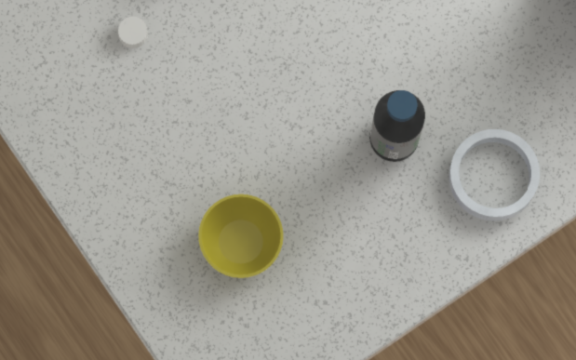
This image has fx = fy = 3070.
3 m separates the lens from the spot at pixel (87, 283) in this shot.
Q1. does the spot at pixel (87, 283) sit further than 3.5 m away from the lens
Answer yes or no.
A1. no

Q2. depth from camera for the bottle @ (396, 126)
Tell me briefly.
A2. 2.31 m from the camera.

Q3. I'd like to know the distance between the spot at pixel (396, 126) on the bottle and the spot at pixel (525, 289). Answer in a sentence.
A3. It comes to 0.73 m.

